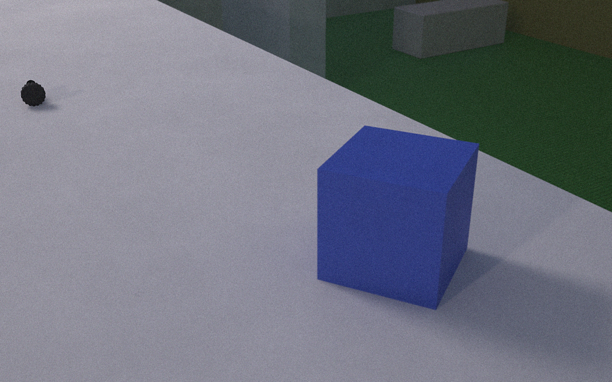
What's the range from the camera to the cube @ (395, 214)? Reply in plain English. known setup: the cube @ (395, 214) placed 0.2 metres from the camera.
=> It's 0.2 metres, as stated.
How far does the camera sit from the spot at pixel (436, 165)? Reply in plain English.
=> The camera is 0.207 metres from the spot at pixel (436, 165).
